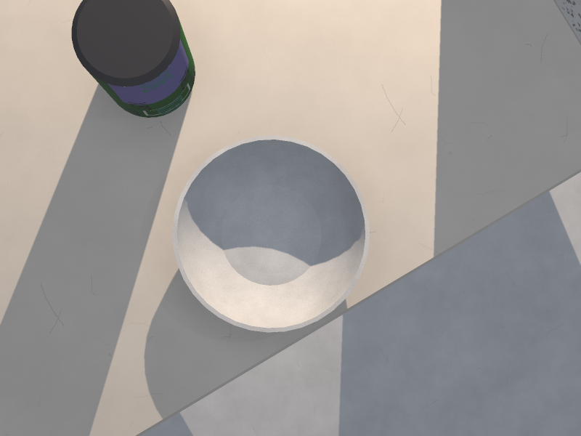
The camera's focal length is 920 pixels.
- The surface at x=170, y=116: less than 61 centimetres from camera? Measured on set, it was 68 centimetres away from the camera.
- No
